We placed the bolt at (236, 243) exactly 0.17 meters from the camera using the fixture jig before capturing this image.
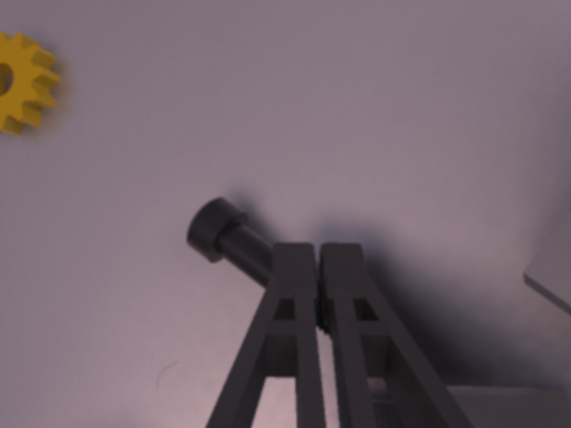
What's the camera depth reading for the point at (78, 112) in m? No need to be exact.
0.2 meters
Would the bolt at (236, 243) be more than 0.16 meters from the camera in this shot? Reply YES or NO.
YES
